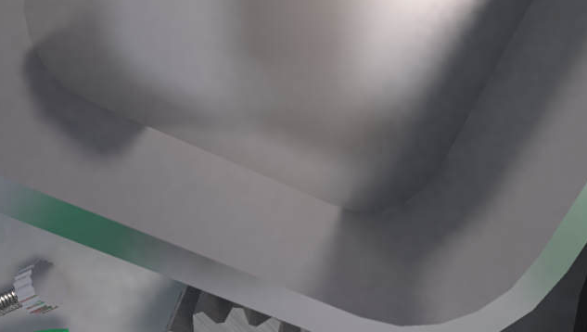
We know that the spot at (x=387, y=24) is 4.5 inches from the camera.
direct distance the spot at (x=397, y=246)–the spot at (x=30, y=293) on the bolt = 3.6 inches
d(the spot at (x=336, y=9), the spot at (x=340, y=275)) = 2.4 inches
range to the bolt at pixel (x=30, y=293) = 4.8 inches
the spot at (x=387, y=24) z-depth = 4.5 inches
